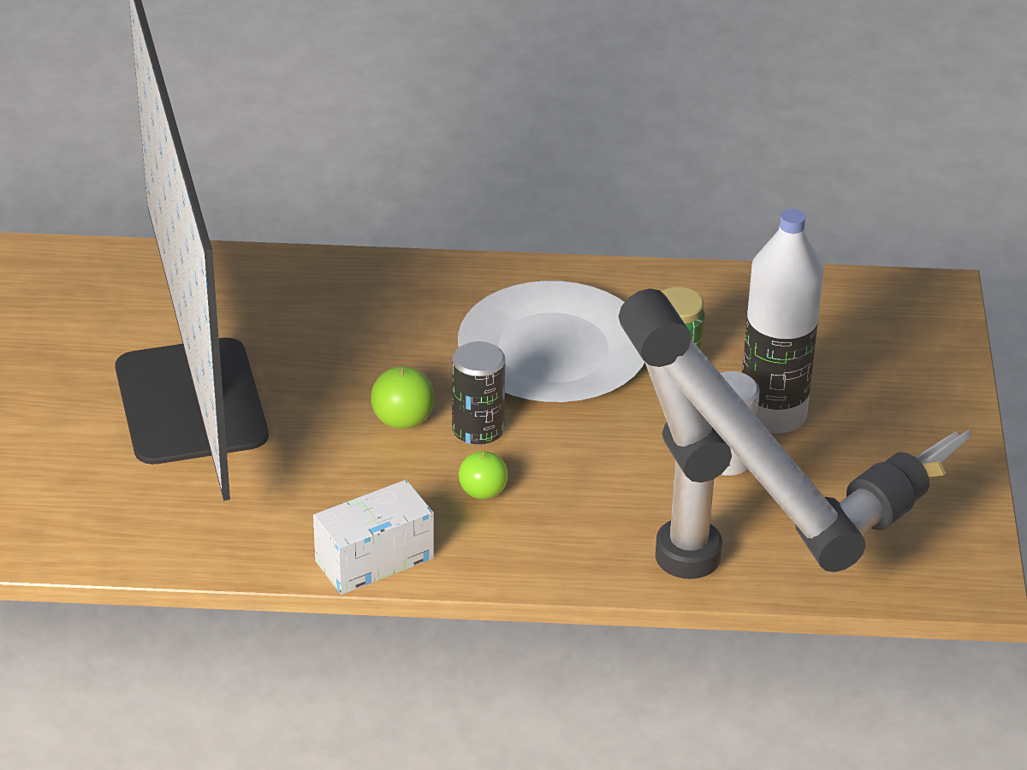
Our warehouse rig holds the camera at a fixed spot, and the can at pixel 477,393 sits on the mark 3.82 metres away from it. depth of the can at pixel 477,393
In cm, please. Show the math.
Depth = 382.0 cm (as stated)
So the depth is 382.0 cm.
